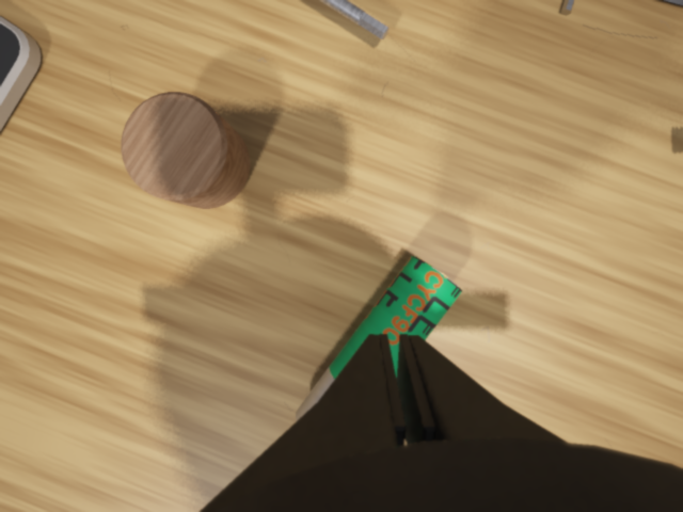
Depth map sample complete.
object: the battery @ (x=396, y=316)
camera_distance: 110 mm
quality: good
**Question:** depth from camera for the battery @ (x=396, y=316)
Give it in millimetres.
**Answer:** From what you told me, 110 mm.

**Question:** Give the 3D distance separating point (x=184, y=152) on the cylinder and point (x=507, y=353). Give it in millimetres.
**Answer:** I get 122 mm.

